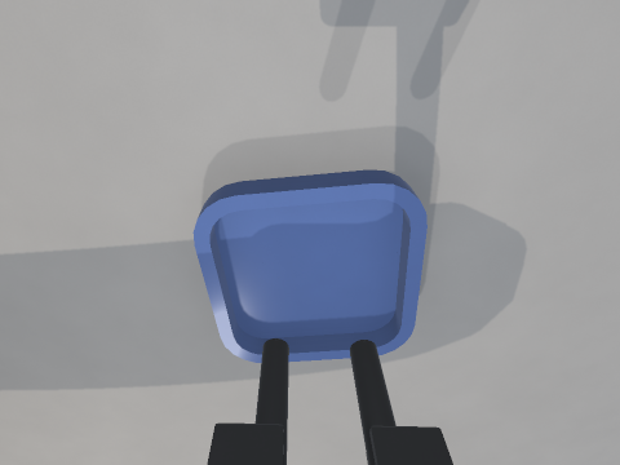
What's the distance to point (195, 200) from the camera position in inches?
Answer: 6.7 in
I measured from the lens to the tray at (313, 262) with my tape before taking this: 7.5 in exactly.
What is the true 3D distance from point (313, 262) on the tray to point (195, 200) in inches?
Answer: 2.7 in
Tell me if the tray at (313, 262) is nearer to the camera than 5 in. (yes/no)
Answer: no
